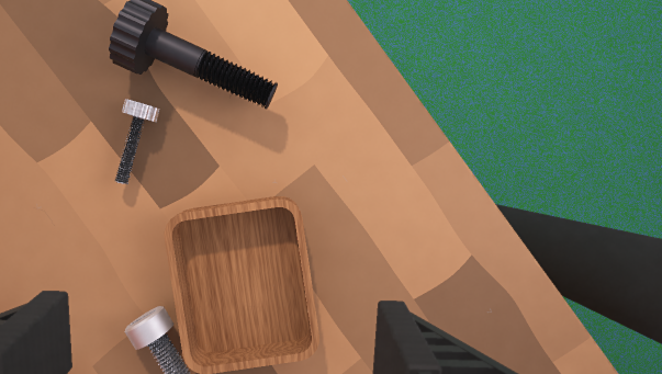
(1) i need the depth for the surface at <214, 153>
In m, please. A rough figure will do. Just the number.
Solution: 0.34
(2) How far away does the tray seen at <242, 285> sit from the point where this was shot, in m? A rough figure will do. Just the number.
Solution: 0.35
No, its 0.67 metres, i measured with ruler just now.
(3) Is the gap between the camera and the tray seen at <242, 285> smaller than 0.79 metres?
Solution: Yes.
